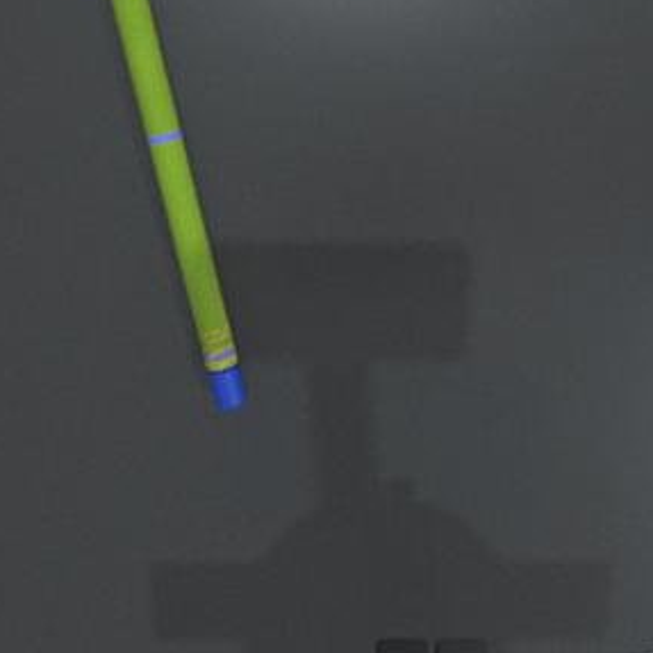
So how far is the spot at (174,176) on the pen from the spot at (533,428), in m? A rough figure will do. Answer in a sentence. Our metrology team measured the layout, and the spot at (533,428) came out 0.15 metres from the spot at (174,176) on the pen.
The vector from the spot at (174,176) on the pen to the spot at (533,428) has a length of 0.15 metres.

